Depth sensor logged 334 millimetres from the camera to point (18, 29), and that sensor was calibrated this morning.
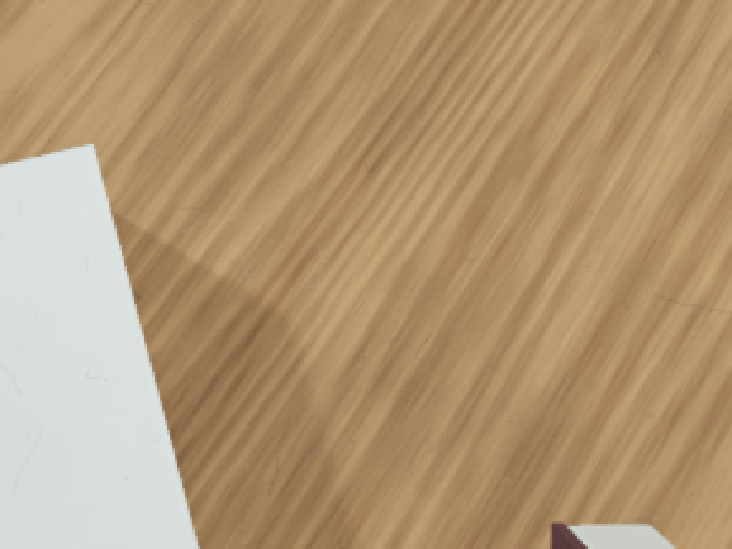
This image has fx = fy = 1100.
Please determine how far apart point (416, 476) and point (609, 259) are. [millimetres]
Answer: ~93 millimetres.
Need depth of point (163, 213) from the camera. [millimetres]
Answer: ~334 millimetres.
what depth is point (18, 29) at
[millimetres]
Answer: 334 millimetres.
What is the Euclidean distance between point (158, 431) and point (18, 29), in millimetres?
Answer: ~149 millimetres.
